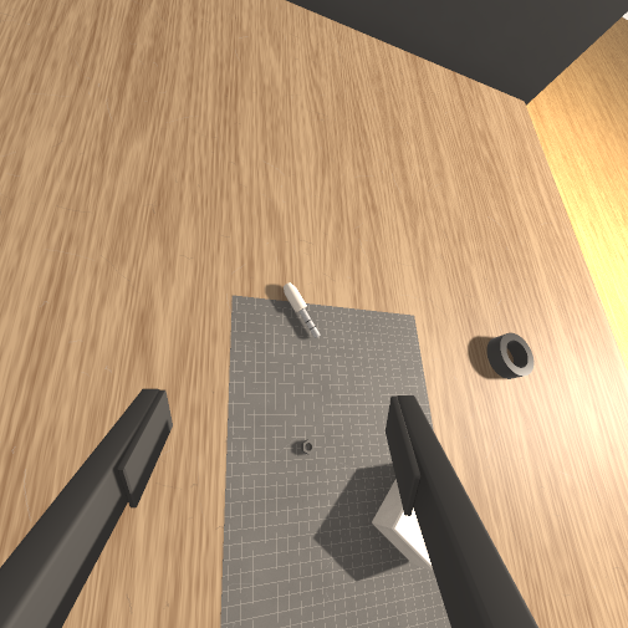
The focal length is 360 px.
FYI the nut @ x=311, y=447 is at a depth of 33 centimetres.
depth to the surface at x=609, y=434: 50 centimetres
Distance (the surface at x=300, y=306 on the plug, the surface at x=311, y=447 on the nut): 13 centimetres
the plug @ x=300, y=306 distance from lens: 36 centimetres
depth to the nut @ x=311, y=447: 33 centimetres
